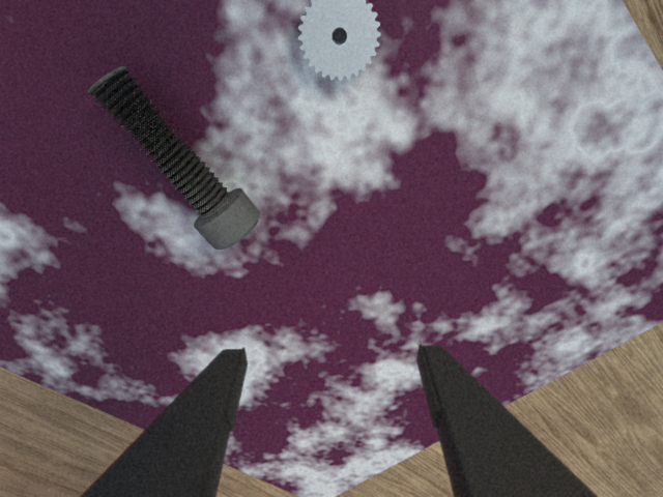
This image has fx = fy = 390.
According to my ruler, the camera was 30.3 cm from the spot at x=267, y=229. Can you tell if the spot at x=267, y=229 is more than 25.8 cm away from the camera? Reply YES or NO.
YES.
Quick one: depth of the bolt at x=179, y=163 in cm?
Around 24.4 cm.
